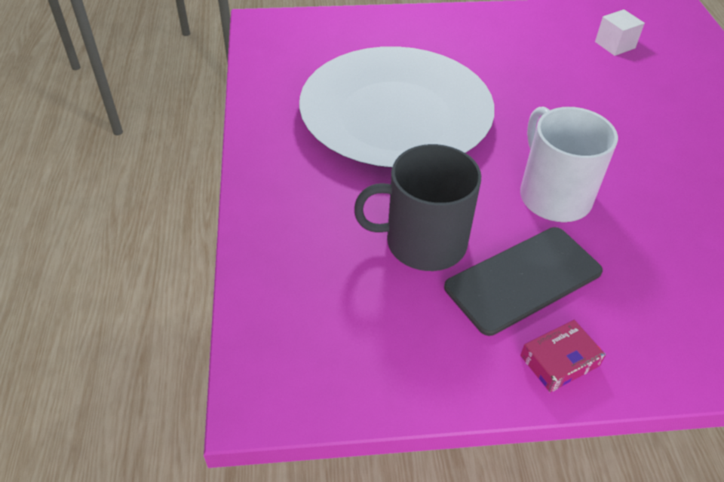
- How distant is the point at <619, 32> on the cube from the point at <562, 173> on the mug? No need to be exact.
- 37cm
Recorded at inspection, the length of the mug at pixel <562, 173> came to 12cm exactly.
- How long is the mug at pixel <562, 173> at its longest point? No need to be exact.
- 12cm
